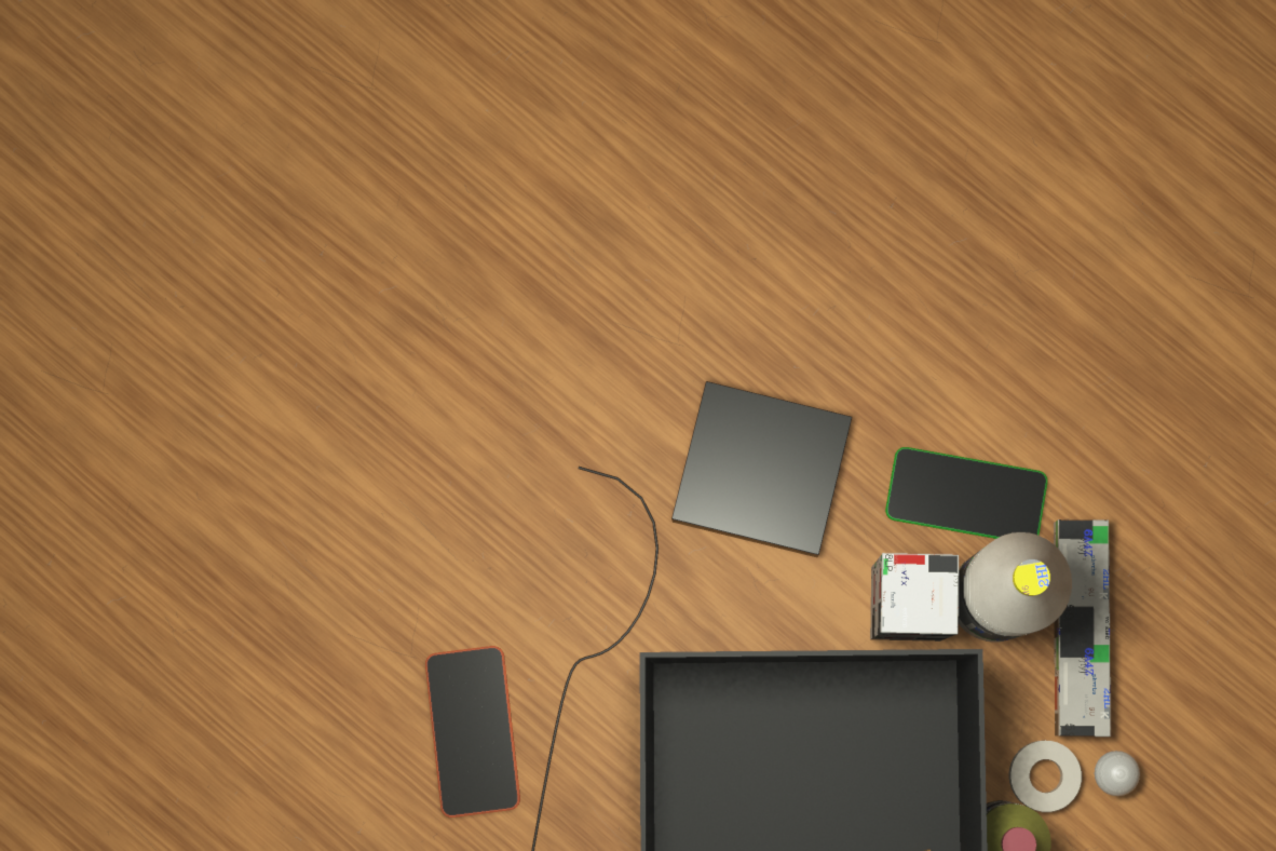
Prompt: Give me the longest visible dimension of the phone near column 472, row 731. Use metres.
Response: 0.16 metres

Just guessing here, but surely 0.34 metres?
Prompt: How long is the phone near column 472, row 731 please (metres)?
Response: 0.16 metres

